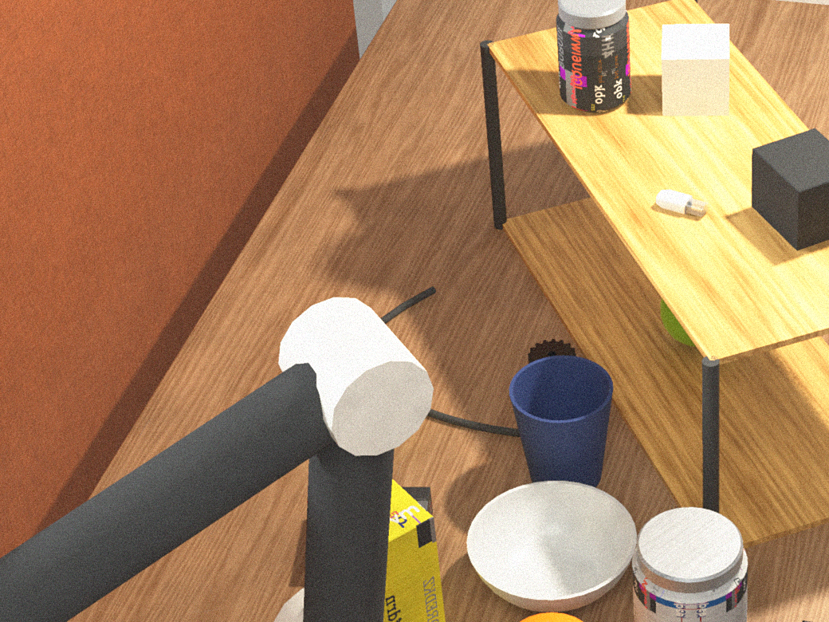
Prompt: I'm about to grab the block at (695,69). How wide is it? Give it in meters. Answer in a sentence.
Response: The physical width of the block at (695,69) comes out to 0.06m.

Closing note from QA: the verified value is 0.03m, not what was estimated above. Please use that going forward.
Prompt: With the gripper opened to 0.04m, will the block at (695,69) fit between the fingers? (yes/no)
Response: yes

